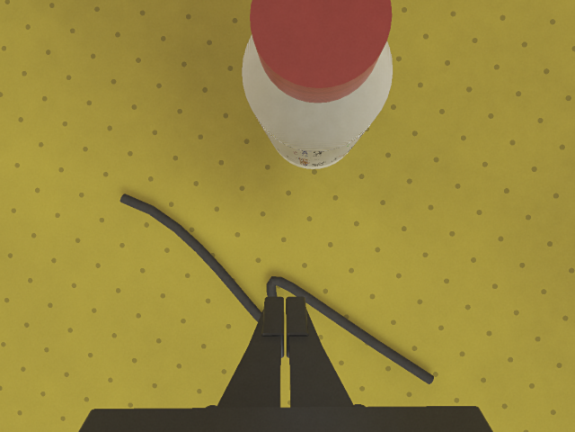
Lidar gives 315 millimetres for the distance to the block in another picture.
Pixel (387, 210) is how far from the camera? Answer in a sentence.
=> It's about 203 millimetres away.
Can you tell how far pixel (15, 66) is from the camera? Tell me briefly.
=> Looks like 210 millimetres.
